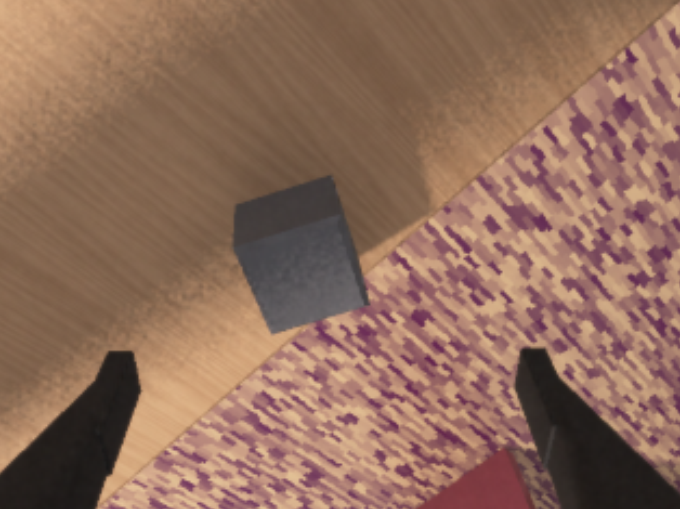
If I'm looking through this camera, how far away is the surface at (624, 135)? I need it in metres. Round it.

It's roughly 1.22 m from the lens.

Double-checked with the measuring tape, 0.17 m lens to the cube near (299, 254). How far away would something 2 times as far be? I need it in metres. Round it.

It works out to 0.34 m.

